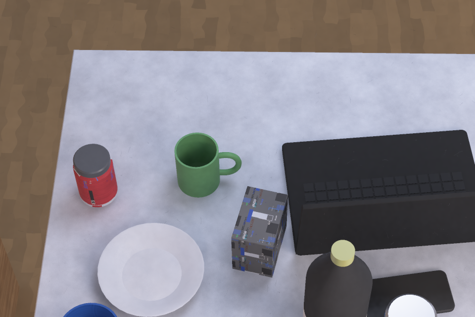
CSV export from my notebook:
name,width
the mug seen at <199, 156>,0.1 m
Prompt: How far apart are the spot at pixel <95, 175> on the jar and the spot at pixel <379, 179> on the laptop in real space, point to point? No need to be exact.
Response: 0.5 m

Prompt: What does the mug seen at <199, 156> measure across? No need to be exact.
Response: 0.1 m

